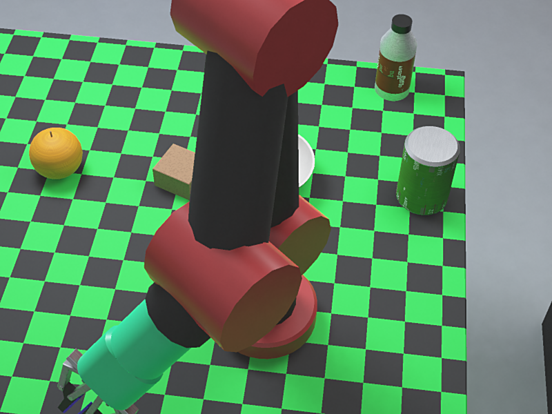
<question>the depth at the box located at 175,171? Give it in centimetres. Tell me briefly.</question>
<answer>Maybe 129.8 cm.</answer>
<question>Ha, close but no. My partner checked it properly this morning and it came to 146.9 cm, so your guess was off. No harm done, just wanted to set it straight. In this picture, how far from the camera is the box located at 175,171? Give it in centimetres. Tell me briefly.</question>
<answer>146.9 cm.</answer>
